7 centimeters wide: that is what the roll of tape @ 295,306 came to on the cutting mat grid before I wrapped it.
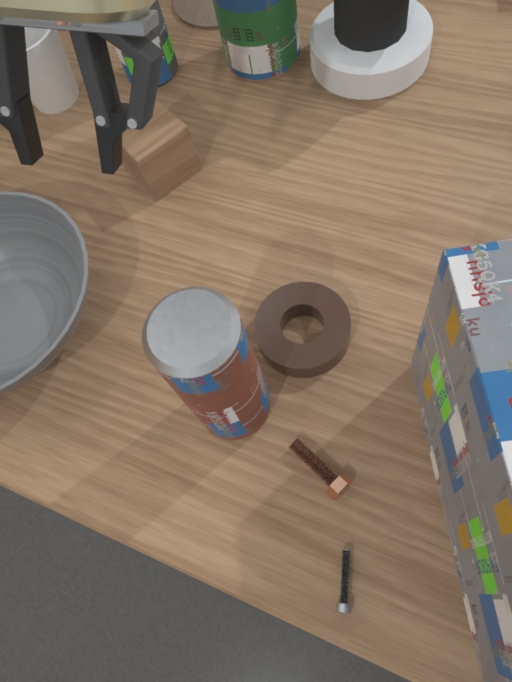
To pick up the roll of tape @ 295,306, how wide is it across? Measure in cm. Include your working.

True span: about 7.0 cm, as given
So the width is 7.0 cm.
